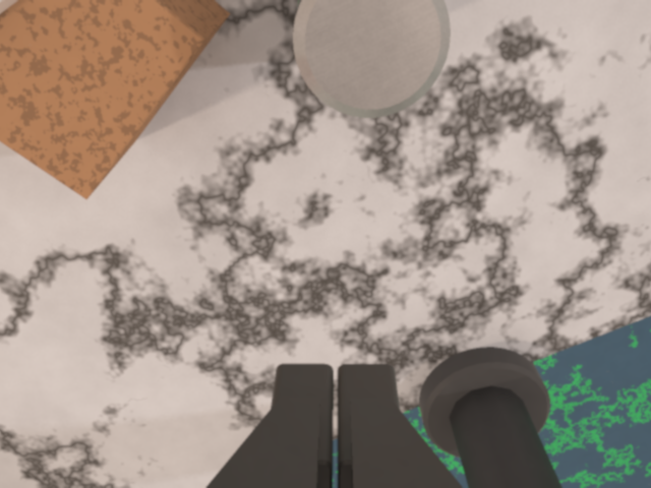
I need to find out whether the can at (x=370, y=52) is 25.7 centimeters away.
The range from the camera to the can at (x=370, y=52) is 20.3 centimeters.
